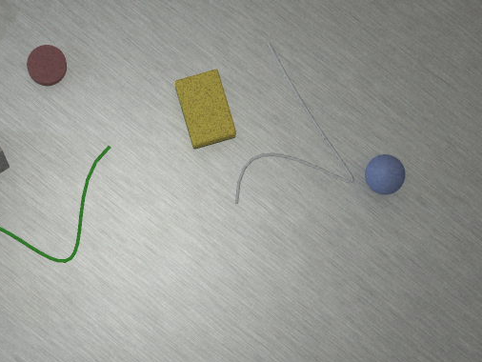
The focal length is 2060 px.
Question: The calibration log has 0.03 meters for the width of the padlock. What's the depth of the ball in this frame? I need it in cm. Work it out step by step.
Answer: Real size: about 5.5 cm
Endpoints: (365, 174), (405, 174)
Size in the image = 405 - 365 = 40 px
Depth = focal length * real size / size in the image = 2060 * 5.5 / 40 = 283.2 cm
